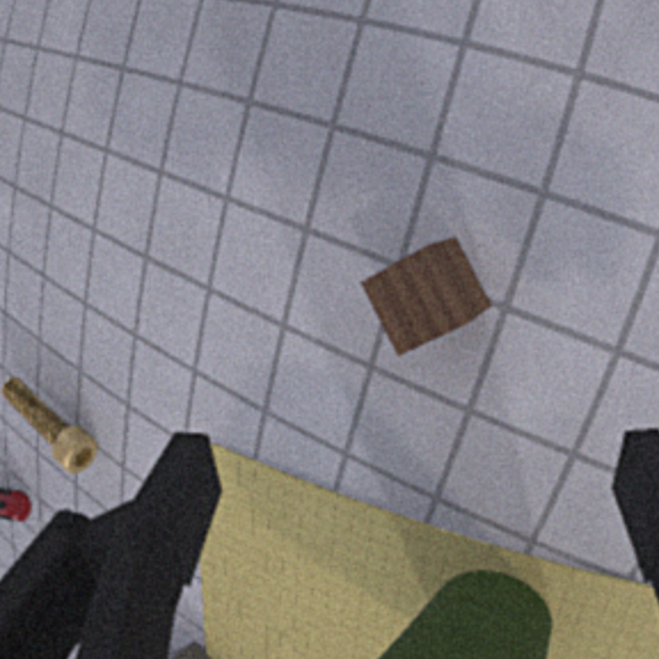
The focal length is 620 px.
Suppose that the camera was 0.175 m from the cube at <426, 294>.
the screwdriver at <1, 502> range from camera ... 0.358 m.
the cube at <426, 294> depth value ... 0.175 m.
